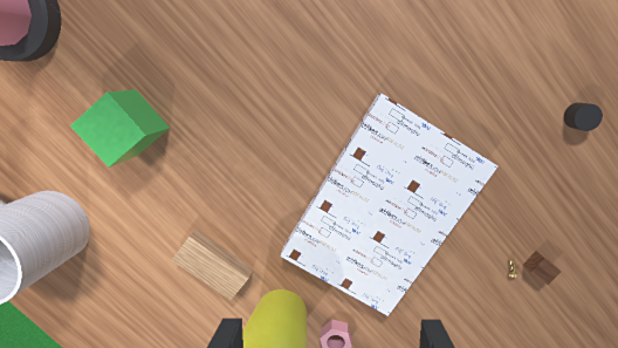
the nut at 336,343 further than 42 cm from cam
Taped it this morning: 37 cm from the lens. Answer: no
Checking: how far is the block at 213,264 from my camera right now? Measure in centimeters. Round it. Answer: 35
